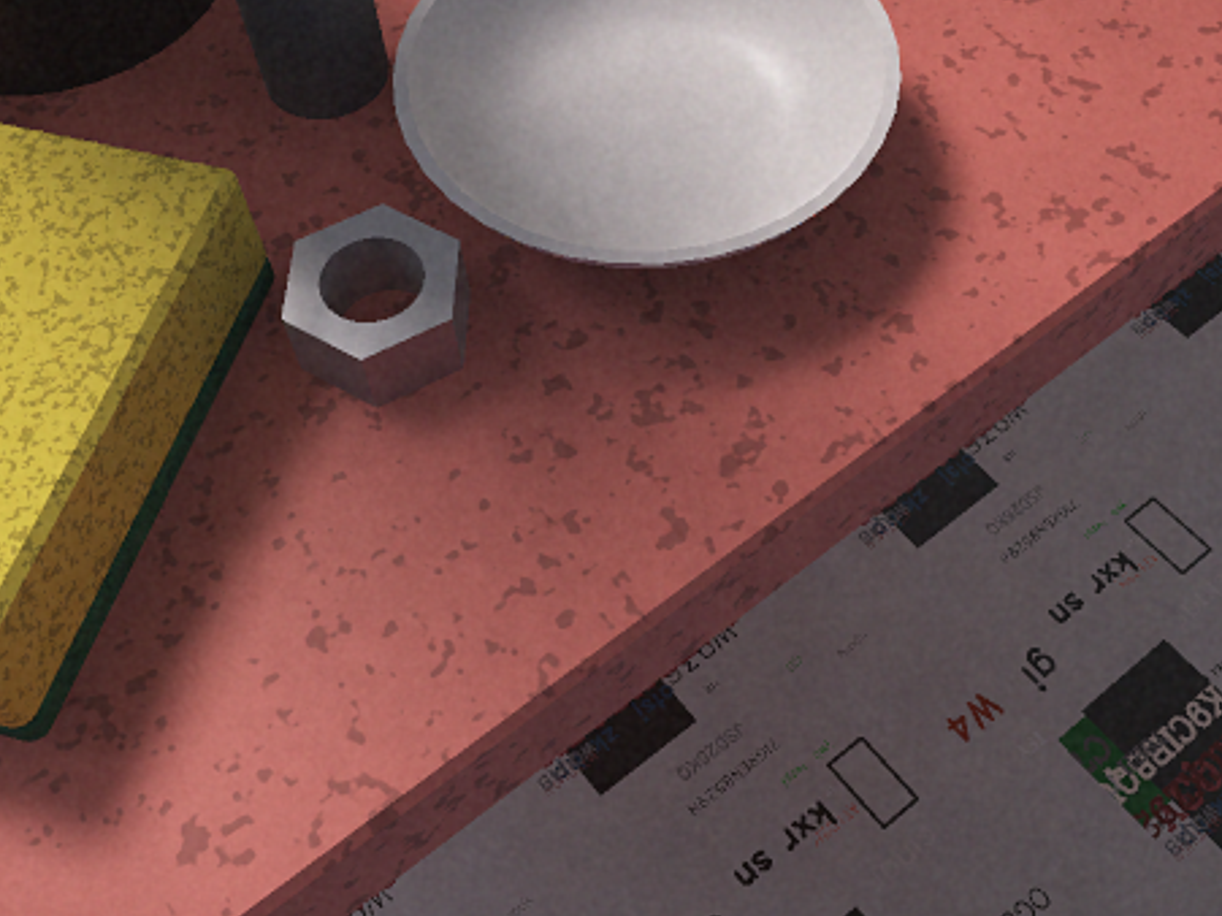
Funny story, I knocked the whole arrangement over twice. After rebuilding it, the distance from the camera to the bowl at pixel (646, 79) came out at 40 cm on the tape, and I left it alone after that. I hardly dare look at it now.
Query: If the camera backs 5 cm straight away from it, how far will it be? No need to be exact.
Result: 45 cm
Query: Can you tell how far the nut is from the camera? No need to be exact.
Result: 36 cm
